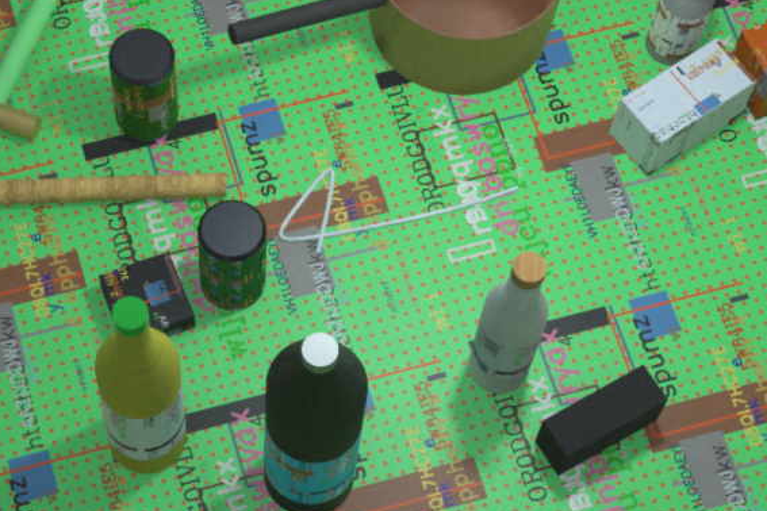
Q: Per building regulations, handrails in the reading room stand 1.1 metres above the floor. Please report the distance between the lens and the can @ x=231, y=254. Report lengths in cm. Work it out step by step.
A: Actual size ≈ 6.3 cm
Opposite edges: (199, 255), (265, 255)
Apparent size = 265 - 199 = 66 px
Focal length ≈ 1930 px
Distance = focal length * actual size / apparent size = 1930 * 6.3 / 66 = 184.2 cm
